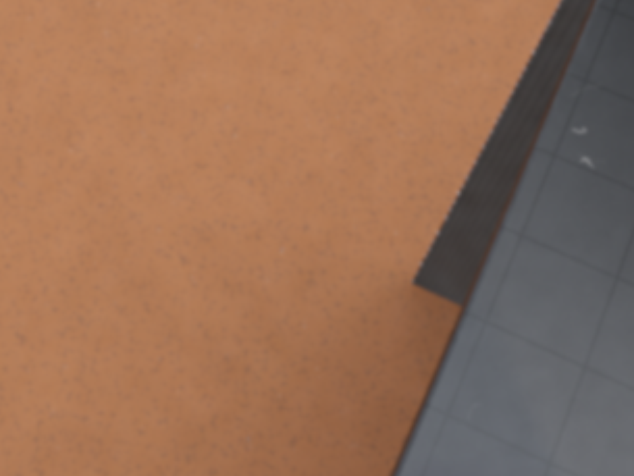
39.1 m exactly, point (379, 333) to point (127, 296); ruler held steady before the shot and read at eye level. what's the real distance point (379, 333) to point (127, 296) About 39.1 cm, going by the photo. Is 39.1 m a typo?
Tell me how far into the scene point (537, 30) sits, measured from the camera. 169.8 cm
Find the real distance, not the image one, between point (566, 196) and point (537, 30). 122.7 cm
